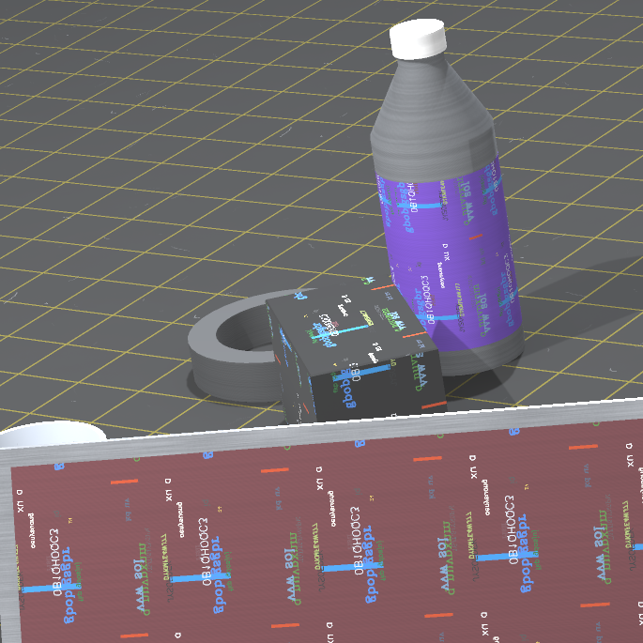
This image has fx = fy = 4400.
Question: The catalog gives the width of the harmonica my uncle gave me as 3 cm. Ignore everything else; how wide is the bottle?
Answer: 7 cm

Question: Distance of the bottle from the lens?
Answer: 242 cm

